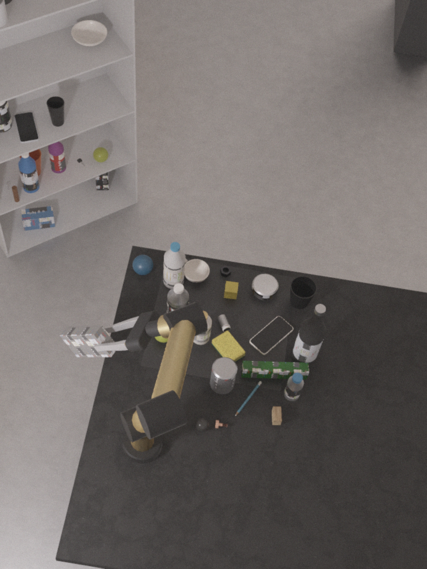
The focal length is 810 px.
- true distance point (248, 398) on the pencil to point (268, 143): 1.9 meters
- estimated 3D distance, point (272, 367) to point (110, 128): 1.61 meters
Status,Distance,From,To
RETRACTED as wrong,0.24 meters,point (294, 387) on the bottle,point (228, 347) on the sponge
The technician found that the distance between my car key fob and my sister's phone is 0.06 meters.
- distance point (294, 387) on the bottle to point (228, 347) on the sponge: 0.25 meters
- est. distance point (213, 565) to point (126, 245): 1.77 meters
